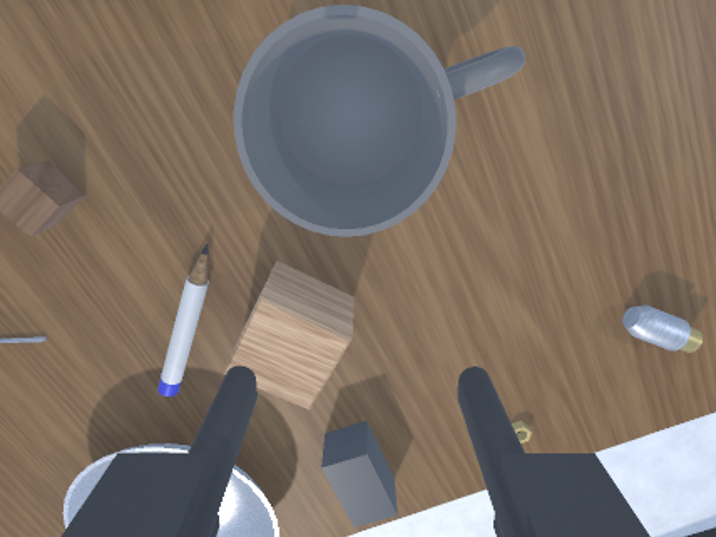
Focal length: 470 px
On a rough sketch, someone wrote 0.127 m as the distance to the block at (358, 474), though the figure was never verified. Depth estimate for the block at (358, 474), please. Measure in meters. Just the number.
0.301

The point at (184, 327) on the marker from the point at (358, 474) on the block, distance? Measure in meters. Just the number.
0.144

